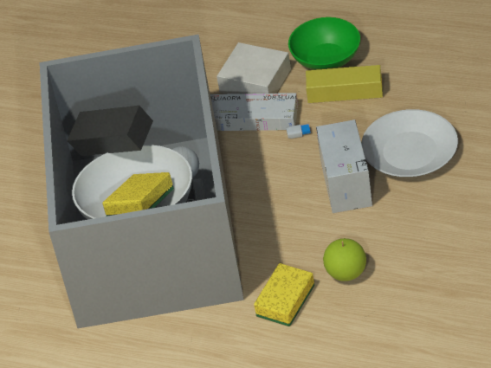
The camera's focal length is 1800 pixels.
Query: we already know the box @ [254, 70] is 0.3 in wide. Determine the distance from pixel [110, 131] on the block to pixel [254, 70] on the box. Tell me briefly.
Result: That's roughly 1.3 feet.
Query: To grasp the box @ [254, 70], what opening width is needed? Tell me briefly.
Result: That 0.3 in doesn't fit this picture. I'd estimate 0.3 feet.
